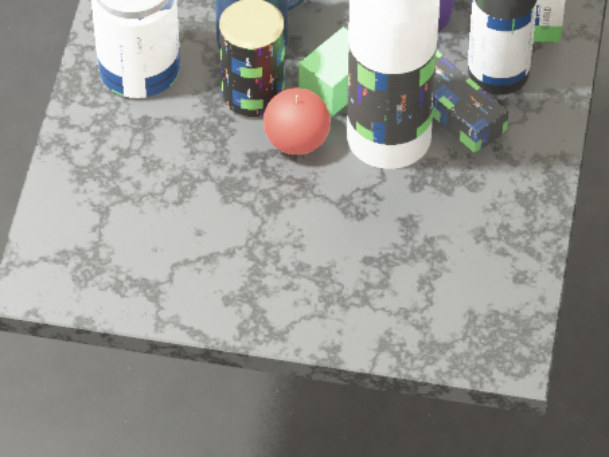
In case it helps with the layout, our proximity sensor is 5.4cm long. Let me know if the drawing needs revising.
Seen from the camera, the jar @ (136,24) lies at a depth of 273cm.
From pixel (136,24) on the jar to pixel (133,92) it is 11cm.
